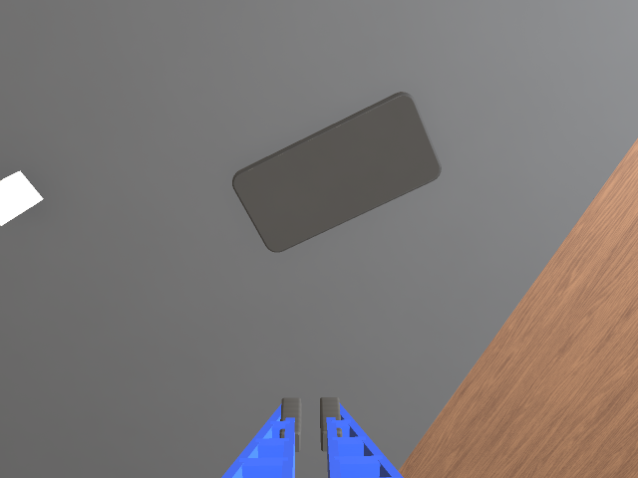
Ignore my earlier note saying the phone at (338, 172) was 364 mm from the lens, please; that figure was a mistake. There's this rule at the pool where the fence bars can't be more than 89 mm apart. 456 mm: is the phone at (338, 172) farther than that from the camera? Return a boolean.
False

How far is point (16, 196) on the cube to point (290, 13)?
Around 222 mm

